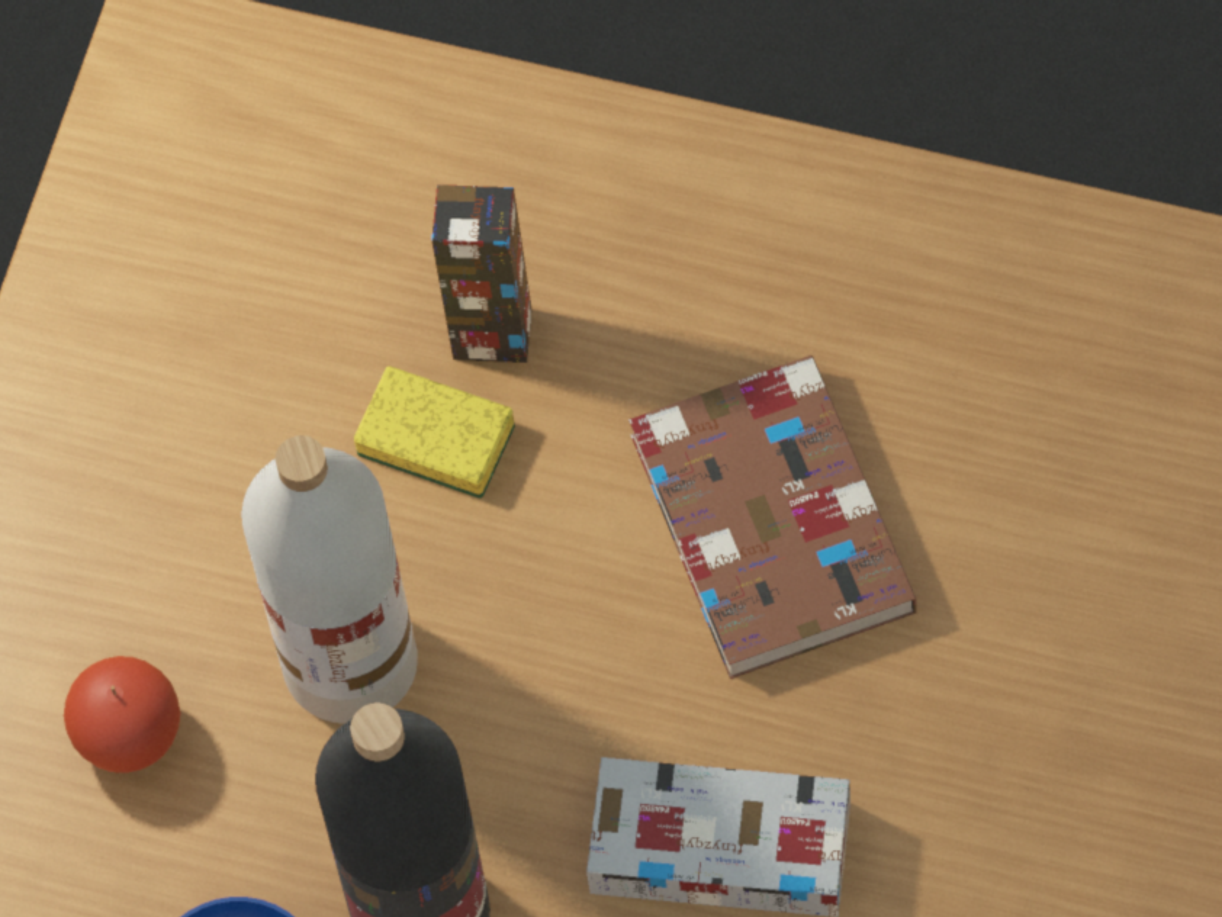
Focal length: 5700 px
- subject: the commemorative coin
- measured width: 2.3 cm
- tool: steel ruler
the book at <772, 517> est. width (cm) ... 13
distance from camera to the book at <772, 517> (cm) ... 367
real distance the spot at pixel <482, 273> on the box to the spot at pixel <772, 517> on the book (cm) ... 24
